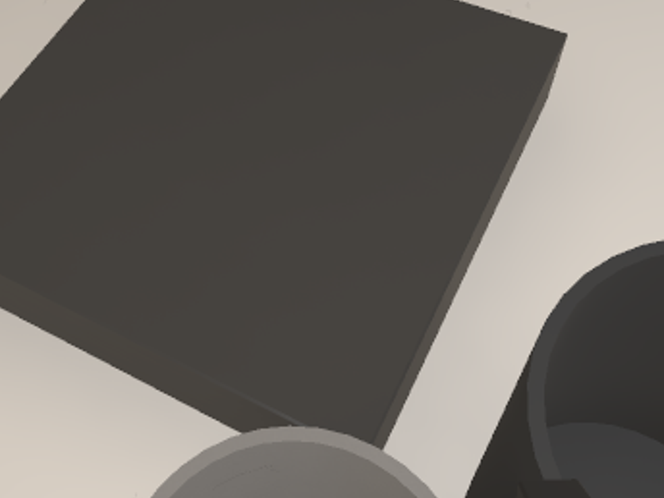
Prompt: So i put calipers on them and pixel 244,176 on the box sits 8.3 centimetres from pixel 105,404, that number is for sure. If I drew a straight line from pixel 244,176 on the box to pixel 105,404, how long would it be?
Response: The segment joining pixel 244,176 on the box and pixel 105,404 has a length of 8.3 centimetres.

